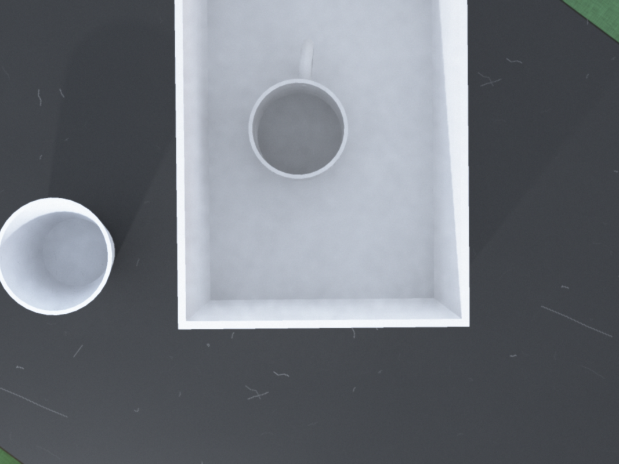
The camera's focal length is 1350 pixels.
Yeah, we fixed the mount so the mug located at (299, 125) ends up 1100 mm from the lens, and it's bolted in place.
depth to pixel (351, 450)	1111 mm
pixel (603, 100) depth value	1105 mm
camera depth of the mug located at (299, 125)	1100 mm
